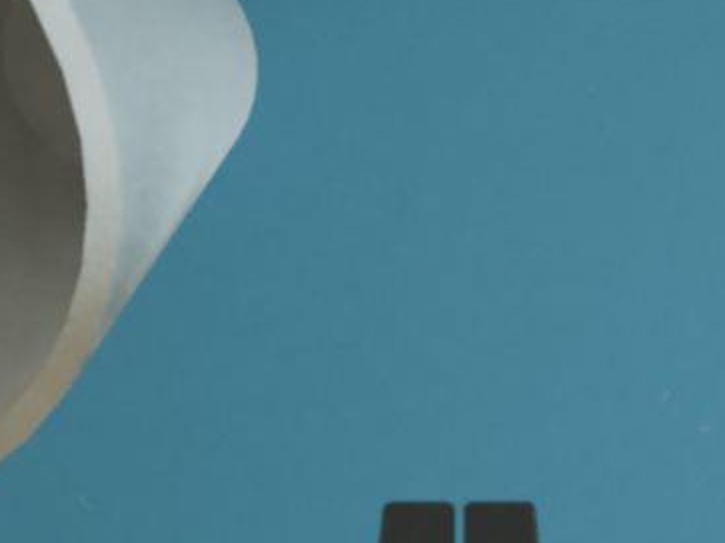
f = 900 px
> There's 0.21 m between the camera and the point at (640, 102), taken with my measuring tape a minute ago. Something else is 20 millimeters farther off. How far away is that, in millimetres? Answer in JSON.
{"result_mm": 230}
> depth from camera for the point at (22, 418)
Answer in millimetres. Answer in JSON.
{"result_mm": 107}
